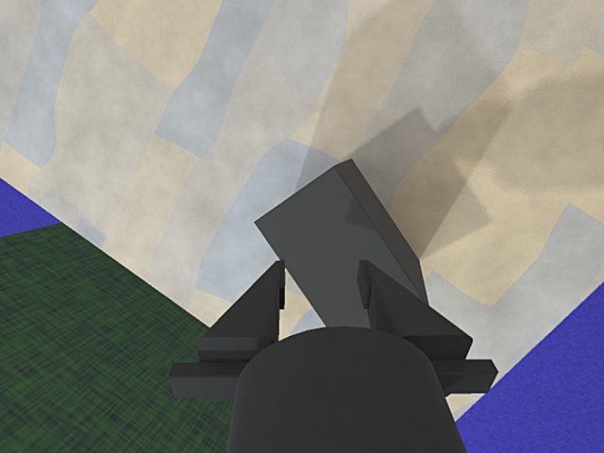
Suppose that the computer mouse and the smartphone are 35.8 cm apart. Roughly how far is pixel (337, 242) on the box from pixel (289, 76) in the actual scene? 15.5 cm
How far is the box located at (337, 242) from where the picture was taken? 21.1 cm
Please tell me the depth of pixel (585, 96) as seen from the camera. 23.7 cm
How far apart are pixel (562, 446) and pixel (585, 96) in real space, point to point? 156.9 cm
